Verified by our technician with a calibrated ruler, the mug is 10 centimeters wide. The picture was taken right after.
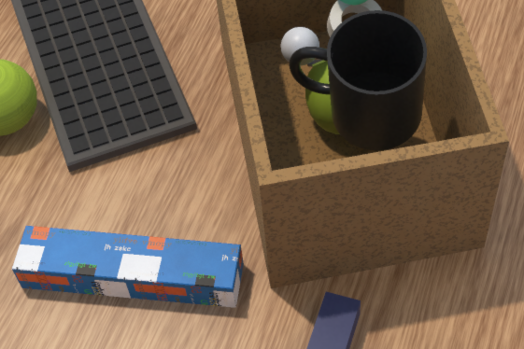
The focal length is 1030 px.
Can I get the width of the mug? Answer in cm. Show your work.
Real size: about 10.0 cm (as stated)
There's nothing to calculate: the width is 10.0 cm.
